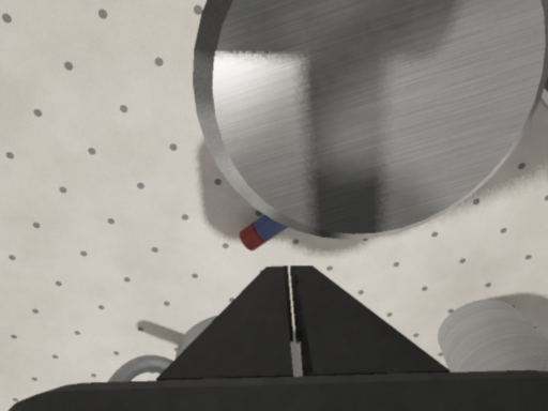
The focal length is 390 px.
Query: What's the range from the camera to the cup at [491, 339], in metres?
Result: About 0.227 meters from the camera.
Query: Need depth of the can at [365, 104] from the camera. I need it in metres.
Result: It's about 0.07 meters away.
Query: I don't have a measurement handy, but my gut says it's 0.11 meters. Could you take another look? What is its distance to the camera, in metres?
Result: Estimated at 0.07 meters.
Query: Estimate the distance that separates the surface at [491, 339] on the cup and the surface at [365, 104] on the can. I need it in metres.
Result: My estimate is 0.215 meters.
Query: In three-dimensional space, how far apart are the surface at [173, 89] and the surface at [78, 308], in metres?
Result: ~0.155 meters
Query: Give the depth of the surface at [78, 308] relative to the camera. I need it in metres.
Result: Depth: 0.246 meters.
